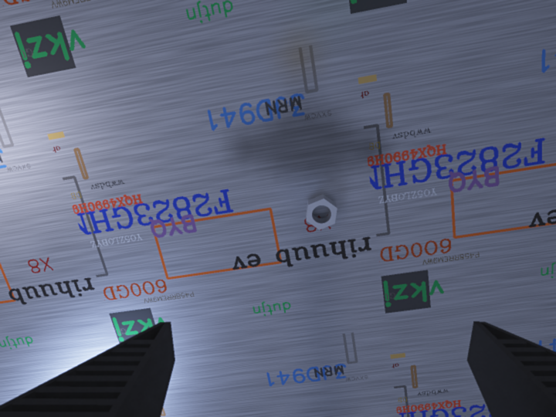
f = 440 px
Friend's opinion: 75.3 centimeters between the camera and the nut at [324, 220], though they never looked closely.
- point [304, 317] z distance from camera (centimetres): 27.3
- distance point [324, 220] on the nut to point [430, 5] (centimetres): 12.1
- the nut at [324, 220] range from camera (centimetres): 24.7
